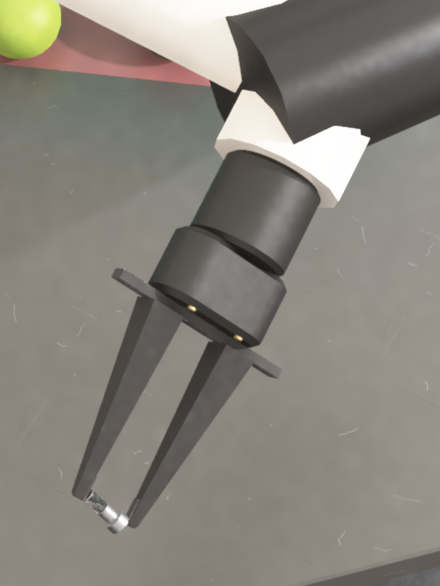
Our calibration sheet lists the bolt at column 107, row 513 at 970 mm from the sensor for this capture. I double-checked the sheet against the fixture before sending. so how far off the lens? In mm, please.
970 mm

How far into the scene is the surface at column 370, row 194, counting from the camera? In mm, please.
~1299 mm

